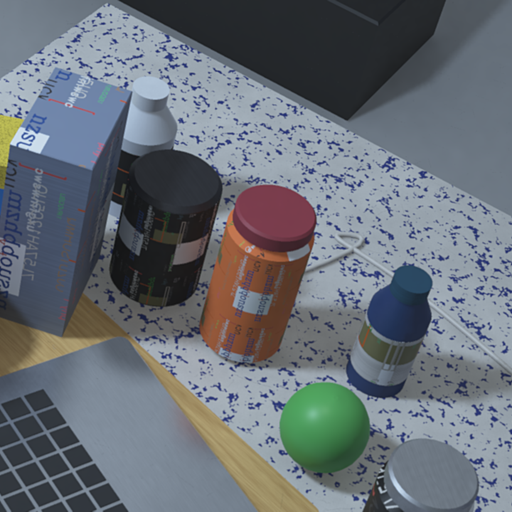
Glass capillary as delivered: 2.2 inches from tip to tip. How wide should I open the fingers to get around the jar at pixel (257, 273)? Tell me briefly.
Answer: Somewhere near 2.6 inches.
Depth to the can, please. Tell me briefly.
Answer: Its depth is about 45.7 inches.
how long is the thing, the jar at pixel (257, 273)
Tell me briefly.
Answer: 5.7 inches.
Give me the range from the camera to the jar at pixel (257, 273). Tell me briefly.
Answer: Estimated at 44.3 inches.
